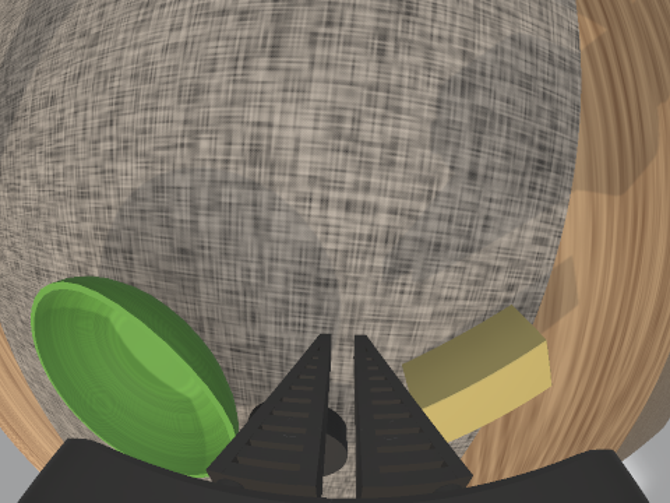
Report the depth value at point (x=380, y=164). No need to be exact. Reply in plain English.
Maybe 11 cm.
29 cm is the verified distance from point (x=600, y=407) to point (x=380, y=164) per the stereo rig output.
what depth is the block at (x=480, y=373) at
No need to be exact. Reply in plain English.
10 cm from the camera.
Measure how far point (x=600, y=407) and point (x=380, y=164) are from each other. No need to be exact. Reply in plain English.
Straight line: 29 cm.
